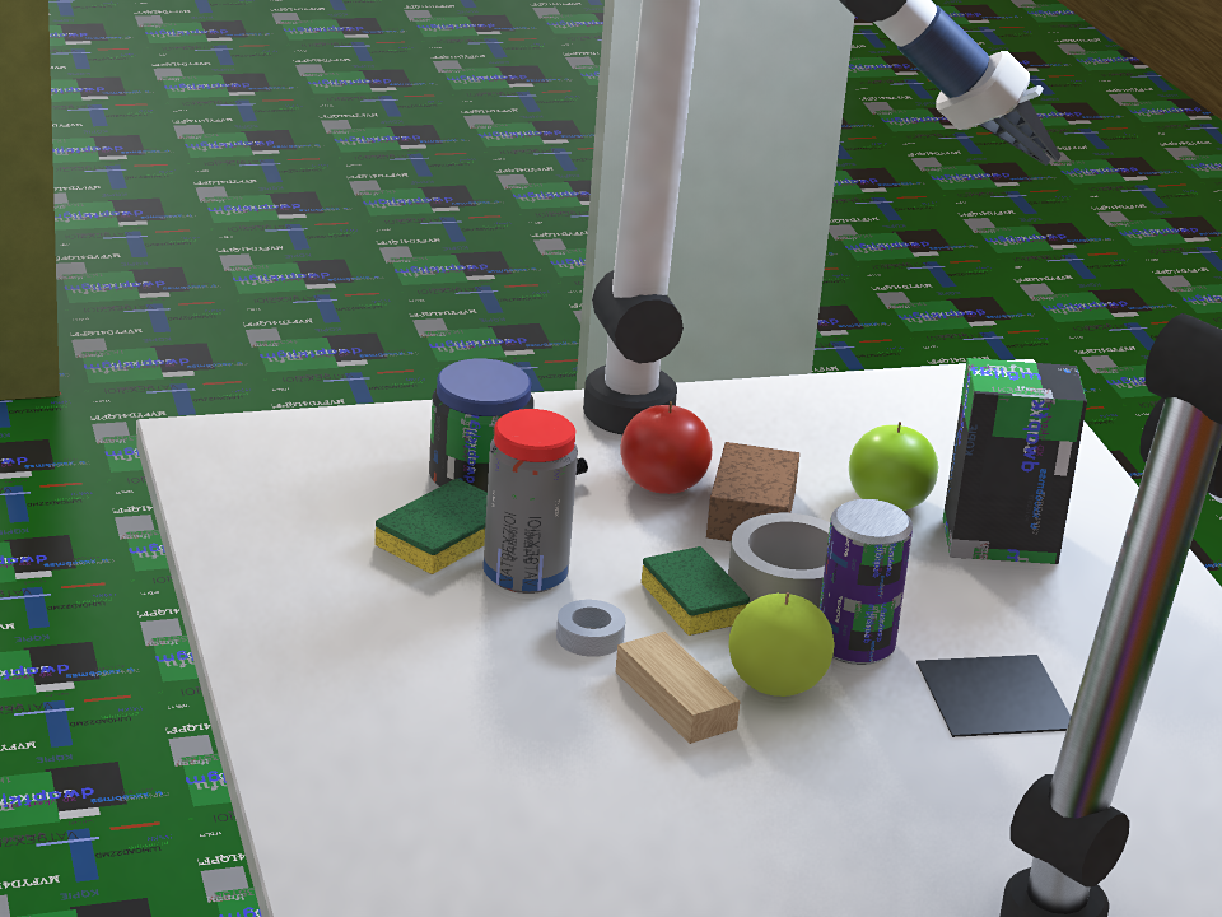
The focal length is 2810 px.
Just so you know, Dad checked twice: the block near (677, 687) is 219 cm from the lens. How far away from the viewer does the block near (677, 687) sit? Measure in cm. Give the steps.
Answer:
Depth = 219.0 cm (your figure)
There's nothing to calculate: the depth is 219.0 cm.
